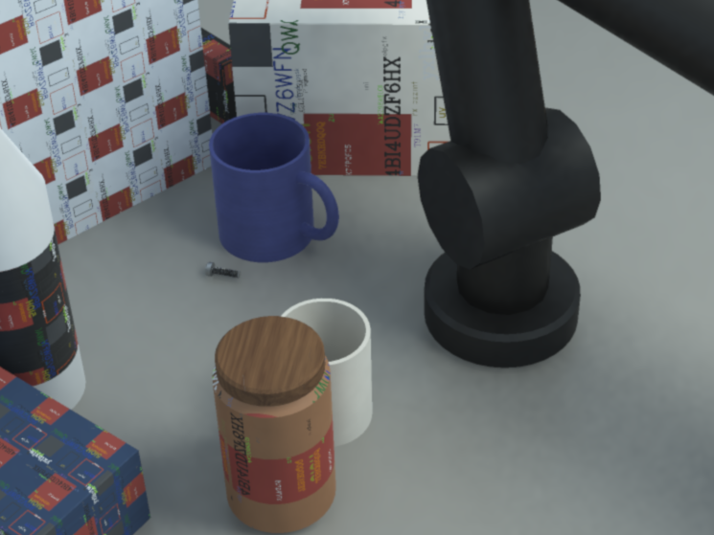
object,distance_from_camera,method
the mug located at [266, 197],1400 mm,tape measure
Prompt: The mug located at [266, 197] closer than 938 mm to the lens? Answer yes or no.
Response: No

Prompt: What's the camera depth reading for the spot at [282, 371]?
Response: 1103 mm

